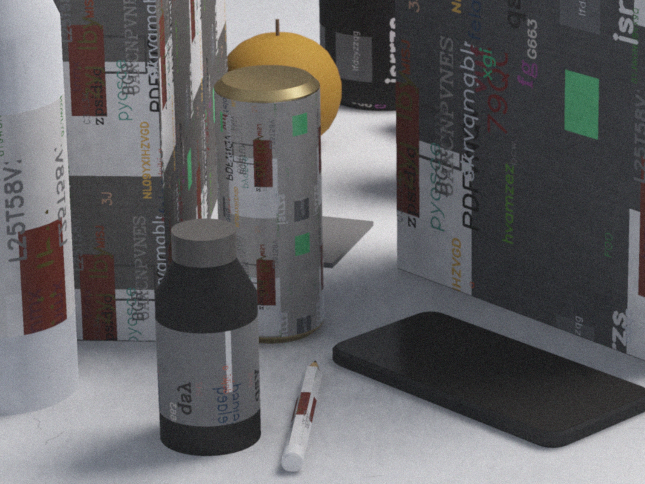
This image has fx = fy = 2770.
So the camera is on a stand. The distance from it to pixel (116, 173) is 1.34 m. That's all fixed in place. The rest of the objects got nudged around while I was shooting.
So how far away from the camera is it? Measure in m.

1.34 m.

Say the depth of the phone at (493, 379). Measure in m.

Around 1.3 m.

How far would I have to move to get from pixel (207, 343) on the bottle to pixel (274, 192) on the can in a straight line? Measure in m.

Around 0.13 m.

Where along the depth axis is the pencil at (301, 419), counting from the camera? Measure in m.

Around 1.25 m.

